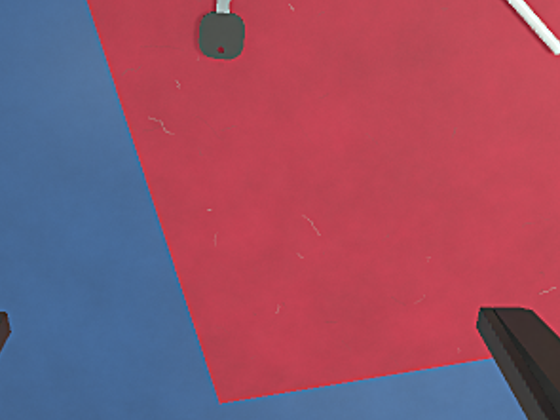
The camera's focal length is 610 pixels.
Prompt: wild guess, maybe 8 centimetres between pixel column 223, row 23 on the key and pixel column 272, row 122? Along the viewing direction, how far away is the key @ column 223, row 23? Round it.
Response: roughly 35 centimetres

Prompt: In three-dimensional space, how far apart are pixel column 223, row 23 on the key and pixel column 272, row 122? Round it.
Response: roughly 7 centimetres

